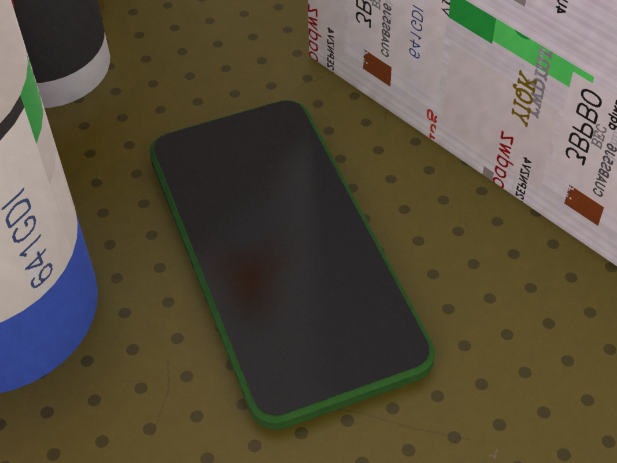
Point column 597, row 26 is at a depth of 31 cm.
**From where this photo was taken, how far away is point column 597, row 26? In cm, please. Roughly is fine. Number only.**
31

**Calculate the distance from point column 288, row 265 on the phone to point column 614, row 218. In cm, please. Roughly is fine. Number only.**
11

